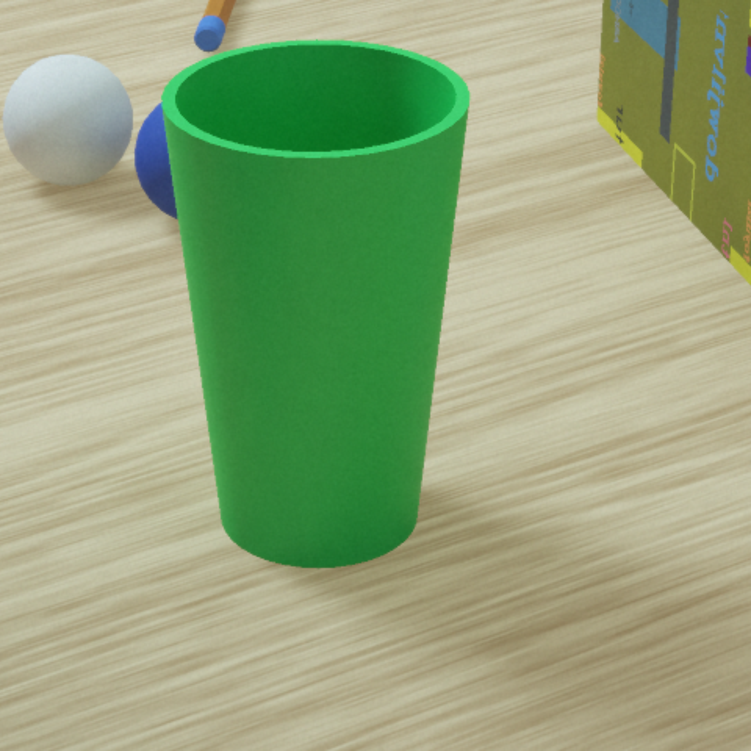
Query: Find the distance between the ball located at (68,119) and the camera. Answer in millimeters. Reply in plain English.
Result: The camera is separated from the ball located at (68,119) by 722 mm.
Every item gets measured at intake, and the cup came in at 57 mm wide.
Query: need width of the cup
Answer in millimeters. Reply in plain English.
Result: The cup has a width of 57 mm.
